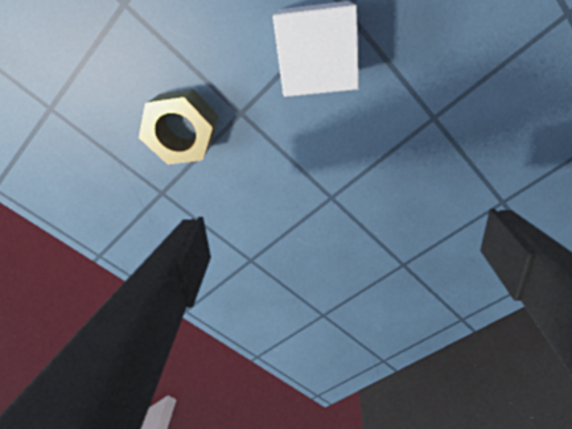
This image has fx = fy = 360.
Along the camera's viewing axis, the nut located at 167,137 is 15 centimetres out.
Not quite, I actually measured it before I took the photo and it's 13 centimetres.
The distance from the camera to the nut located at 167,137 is 13 centimetres.
